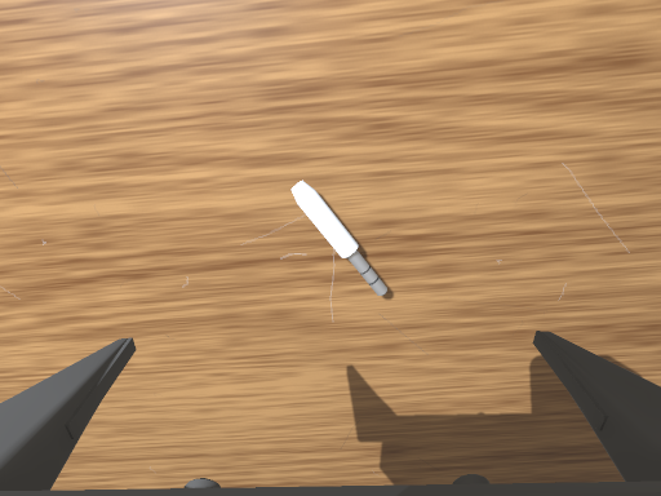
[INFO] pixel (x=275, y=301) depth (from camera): 201 mm
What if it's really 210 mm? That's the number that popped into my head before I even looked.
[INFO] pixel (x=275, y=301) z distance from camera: 201 mm
